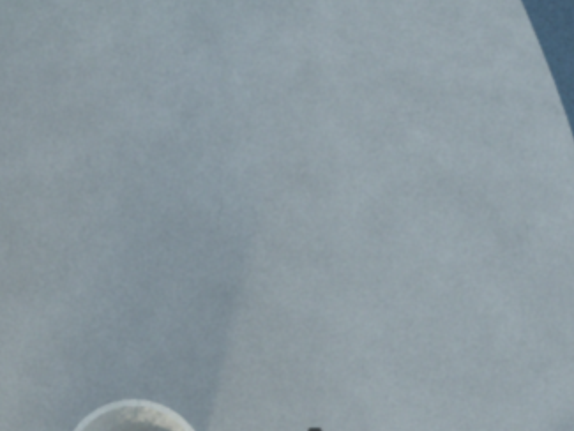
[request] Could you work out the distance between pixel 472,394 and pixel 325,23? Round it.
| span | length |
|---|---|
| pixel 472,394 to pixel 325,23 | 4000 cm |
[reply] 4000 cm can't be right. It looks like about 35 cm.
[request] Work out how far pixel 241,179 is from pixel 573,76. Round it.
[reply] Roughly 135 cm
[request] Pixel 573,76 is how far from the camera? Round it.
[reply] Roughly 144 cm
